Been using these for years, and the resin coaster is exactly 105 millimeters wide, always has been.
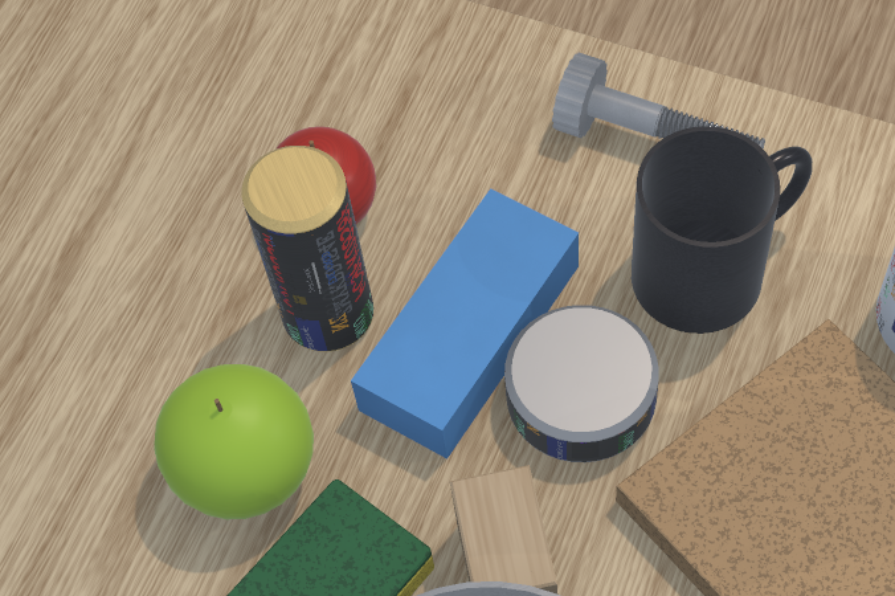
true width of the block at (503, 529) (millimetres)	41
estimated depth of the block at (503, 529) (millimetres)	823
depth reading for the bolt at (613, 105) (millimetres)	974
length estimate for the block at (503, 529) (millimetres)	59
